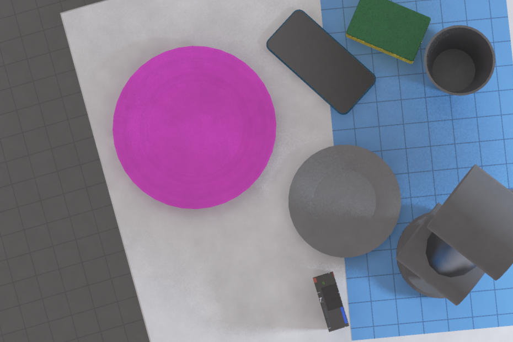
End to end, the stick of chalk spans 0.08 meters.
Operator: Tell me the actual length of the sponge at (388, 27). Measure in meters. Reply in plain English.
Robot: The span of the sponge at (388, 27) along its longest direction is 0.1 meters.
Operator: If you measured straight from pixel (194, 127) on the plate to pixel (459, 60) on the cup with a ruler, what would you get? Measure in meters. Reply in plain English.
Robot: A straight line from pixel (194, 127) on the plate to pixel (459, 60) on the cup would be 0.37 meters long.
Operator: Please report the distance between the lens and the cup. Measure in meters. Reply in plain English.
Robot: The distance from the camera to the cup is 2.06 meters.
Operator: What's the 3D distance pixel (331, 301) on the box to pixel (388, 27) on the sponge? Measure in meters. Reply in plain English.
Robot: The straight-line distance between pixel (331, 301) on the box and pixel (388, 27) on the sponge is 0.37 meters.
